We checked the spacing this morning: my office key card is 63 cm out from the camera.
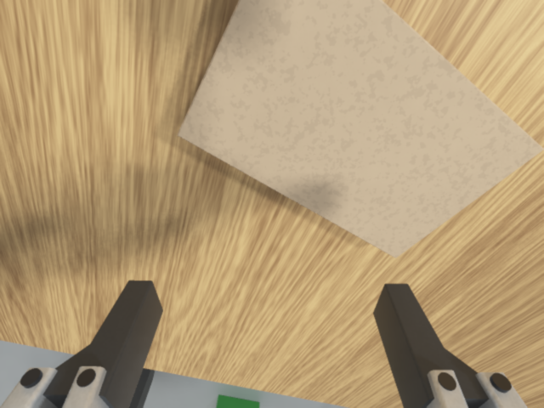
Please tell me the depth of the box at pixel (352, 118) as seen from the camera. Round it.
Approx. 16 cm.
